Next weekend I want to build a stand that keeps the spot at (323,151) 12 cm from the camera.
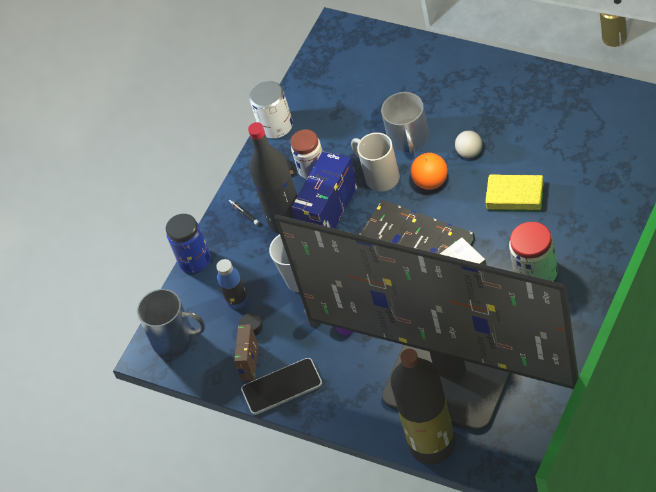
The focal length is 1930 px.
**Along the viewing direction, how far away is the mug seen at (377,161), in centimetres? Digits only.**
389

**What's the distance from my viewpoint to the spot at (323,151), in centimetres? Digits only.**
394

